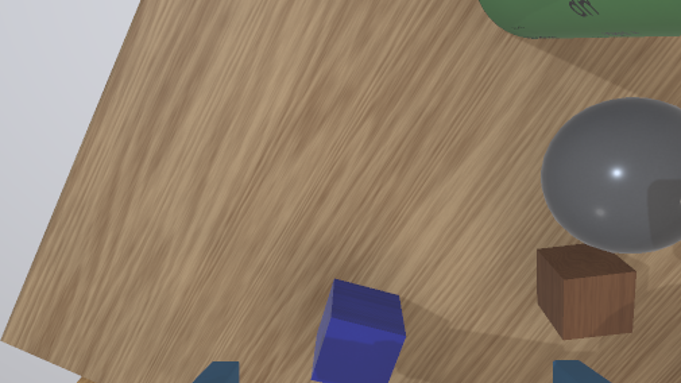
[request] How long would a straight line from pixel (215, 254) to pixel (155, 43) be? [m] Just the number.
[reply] 0.092
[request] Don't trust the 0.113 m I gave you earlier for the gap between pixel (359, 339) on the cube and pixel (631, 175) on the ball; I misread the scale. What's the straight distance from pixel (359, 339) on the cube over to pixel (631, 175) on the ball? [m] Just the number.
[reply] 0.115
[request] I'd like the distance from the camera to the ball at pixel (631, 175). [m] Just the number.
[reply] 0.139
